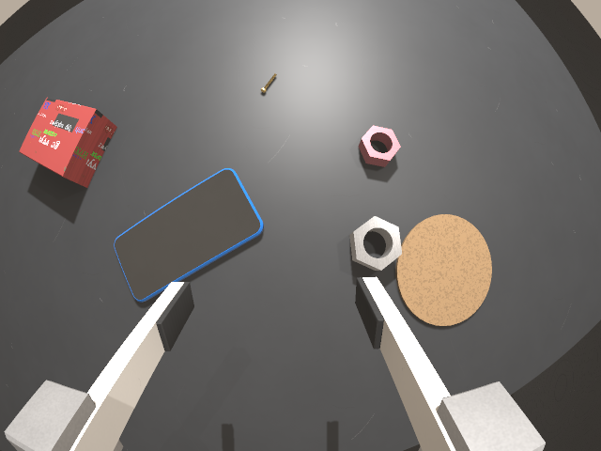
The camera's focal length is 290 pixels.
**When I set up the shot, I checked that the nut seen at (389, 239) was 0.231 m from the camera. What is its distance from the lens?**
0.231 m

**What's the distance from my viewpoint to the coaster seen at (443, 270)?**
0.234 m

